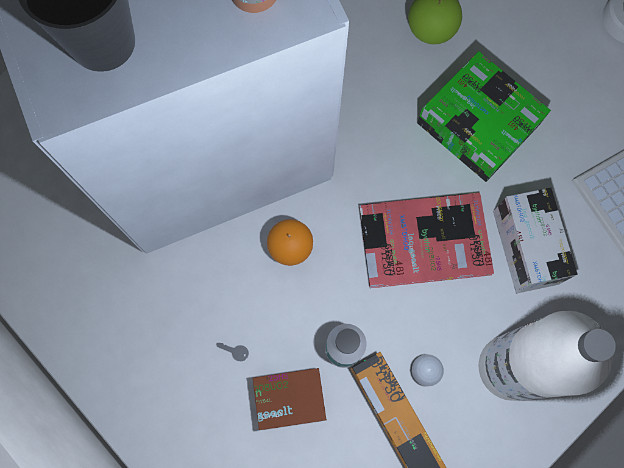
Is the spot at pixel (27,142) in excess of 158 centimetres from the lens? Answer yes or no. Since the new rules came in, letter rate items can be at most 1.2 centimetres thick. No
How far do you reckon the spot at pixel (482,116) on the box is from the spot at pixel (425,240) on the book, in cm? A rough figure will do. roughly 19 centimetres
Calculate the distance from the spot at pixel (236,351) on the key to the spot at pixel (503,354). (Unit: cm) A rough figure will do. The distance is about 35 centimetres.
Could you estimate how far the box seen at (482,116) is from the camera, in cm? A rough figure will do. I'd say 102 centimetres.
